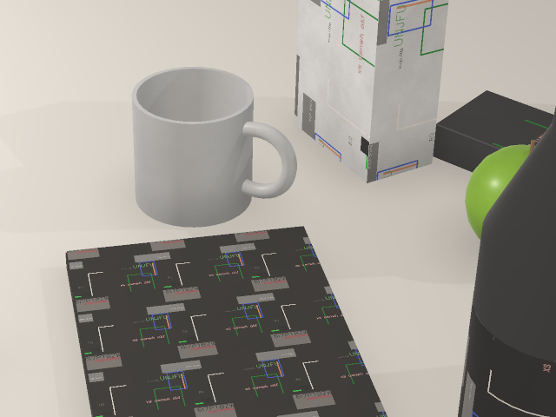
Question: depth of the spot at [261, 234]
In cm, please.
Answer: 86.7 centimeters.

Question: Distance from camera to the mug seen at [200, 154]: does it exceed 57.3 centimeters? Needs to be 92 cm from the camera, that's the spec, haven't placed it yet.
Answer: Yes.

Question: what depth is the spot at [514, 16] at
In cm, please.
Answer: 118.7 centimeters.

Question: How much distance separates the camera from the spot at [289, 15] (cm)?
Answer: 117.8 centimeters.

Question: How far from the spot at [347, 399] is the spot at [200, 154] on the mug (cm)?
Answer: 20.9 centimeters.

